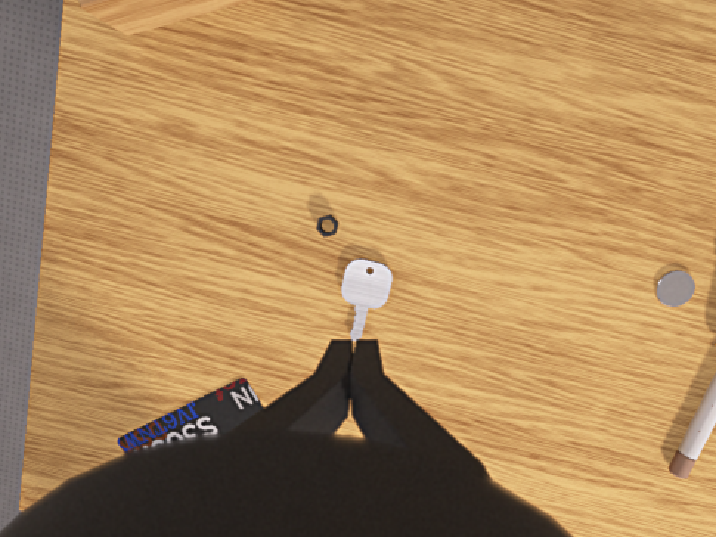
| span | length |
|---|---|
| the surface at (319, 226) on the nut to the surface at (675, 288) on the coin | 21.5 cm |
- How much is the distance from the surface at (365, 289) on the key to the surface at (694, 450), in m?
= 0.229
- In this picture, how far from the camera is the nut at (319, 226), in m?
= 0.248
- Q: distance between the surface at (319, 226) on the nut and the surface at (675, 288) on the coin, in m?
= 0.215
